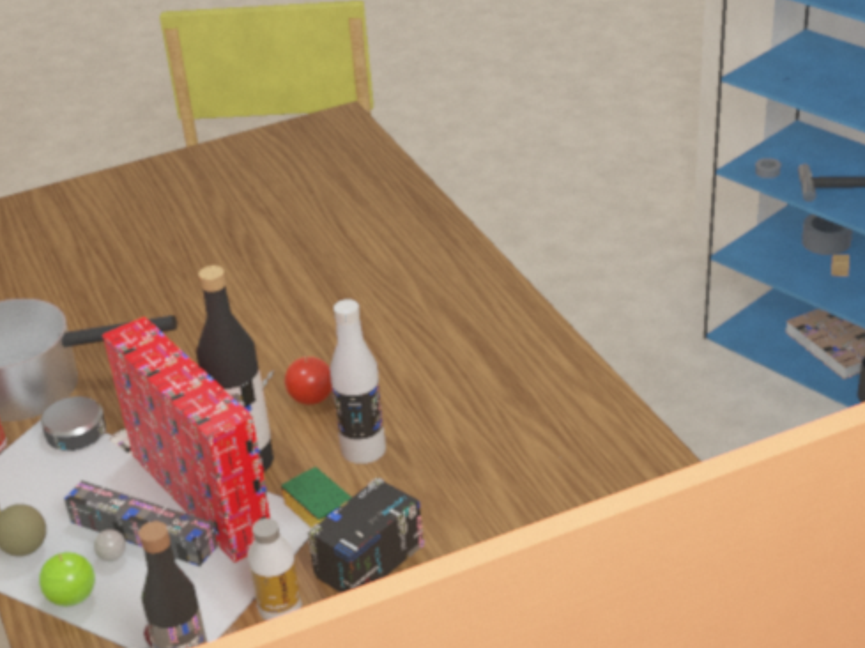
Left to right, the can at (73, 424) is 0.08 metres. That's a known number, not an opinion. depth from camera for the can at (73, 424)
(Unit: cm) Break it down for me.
True size ≈ 8.0 cm (as stated)
Edges: (43, 431), (103, 416)
Size in the image = √((103 − 43)² + (431 − 416)²) = 62 px
Focal length ≈ 1530 px
Depth = focal length × true size ÷ size in the image = 1530 × 8.0 ÷ 62 = 197.4 cm
